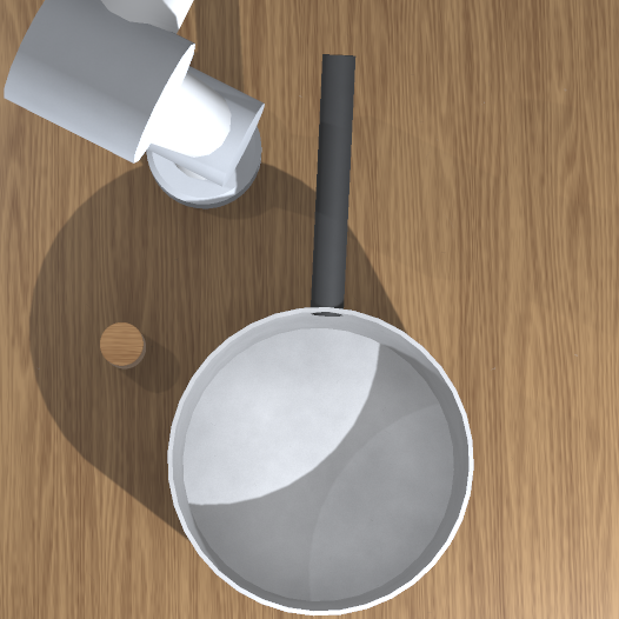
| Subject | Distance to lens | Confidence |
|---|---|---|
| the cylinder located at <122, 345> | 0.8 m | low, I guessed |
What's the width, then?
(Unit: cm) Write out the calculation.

Depth ≈ 186.2 cm
Edges: (100, 345), (145, 345)
Size in pixels = 145 - 100 = 45 px
Focal length ≈ 2720 px
True size = depth · size in pixels / focal length = 186.2 · 45 / 2720 = 3.1 cm
